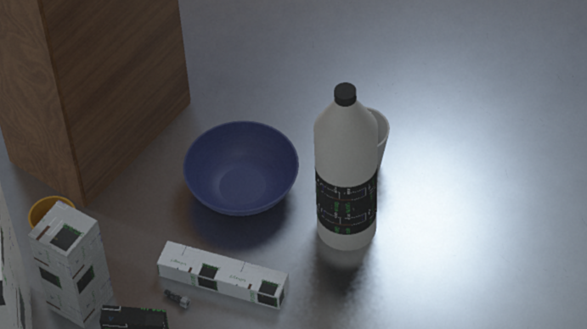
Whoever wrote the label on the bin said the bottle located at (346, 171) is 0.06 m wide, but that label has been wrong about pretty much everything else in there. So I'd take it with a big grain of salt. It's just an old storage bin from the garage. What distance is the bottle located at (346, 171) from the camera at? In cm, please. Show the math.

Real size ≈ 8.4 cm
Endpoints: (315, 166), (376, 166)
Apparent size = 376 - 315 = 61 px
Focal length ≈ 1600 px
Depth = focal length × real size / apparent size = 1600 × 8.4 / 61 = 220.3 cm
